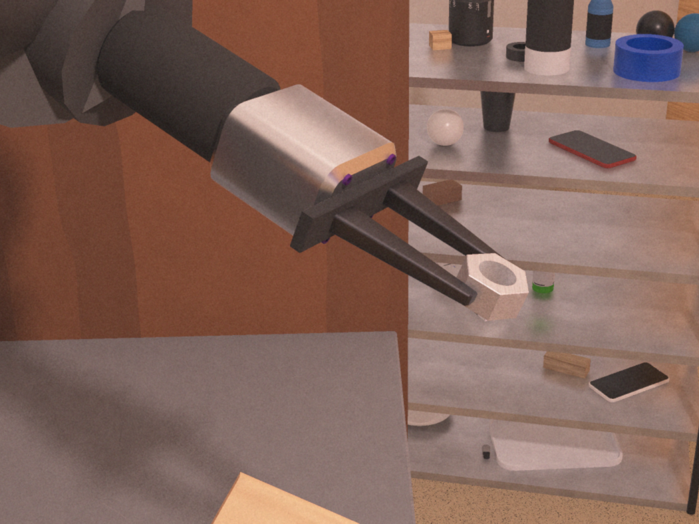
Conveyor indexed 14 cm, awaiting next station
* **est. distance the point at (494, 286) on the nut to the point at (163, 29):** 19 cm.
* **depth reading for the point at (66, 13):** 50 cm.
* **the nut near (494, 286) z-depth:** 46 cm.
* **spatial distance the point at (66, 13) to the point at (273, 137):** 11 cm.
